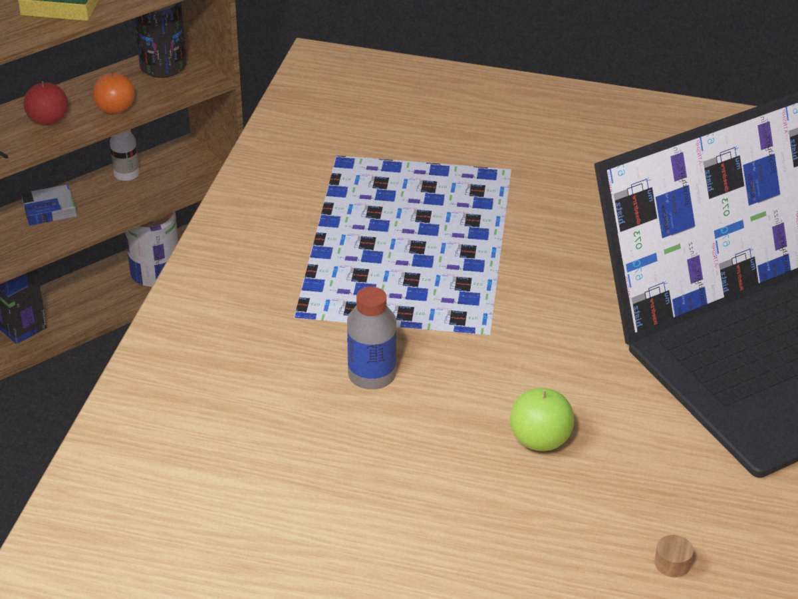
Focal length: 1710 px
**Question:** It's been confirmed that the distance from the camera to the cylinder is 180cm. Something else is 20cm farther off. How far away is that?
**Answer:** 200cm

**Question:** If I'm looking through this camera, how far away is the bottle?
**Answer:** 197cm

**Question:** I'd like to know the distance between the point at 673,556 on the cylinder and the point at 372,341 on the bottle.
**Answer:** 43cm

